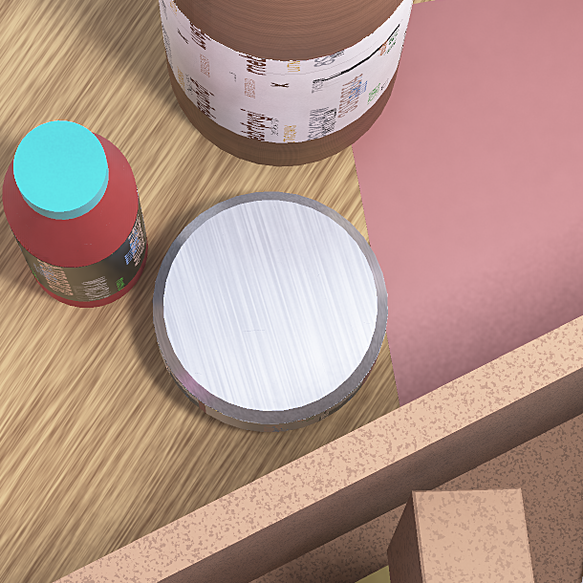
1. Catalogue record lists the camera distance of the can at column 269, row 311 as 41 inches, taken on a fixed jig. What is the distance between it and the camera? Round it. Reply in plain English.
From what you told me, 41 inches.
